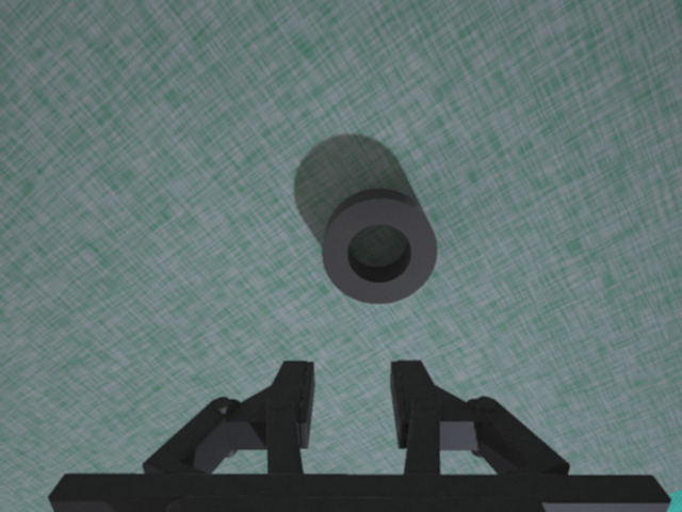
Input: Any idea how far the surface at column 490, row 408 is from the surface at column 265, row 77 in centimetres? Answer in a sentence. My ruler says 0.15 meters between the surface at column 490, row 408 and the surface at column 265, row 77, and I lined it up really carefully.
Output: Measured point to point, the surface at column 490, row 408 and the surface at column 265, row 77 are 15cm apart.
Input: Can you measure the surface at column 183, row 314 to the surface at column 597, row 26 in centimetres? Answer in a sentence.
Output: The surface at column 183, row 314 and the surface at column 597, row 26 are 23cm apart.
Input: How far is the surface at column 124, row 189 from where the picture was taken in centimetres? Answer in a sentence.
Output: The camera depth at the surface at column 124, row 189 is 19.3cm.
